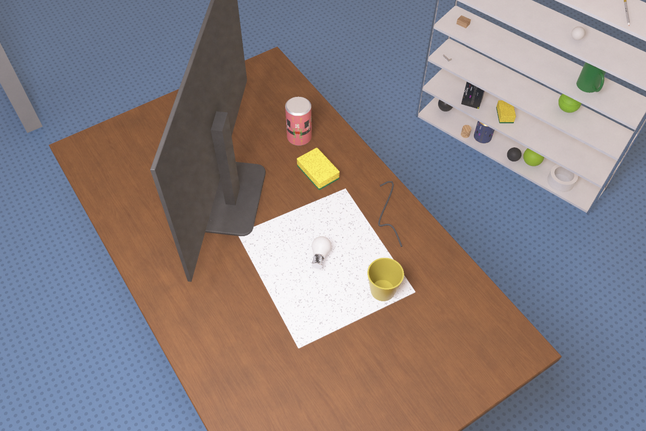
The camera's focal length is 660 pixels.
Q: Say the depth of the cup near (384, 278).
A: 4.9 ft
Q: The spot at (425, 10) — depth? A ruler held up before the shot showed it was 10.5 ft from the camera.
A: 10.5 ft
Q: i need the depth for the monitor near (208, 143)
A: 4.6 ft
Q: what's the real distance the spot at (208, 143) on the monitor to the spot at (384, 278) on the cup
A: 1.6 ft
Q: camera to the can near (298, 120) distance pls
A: 5.4 ft
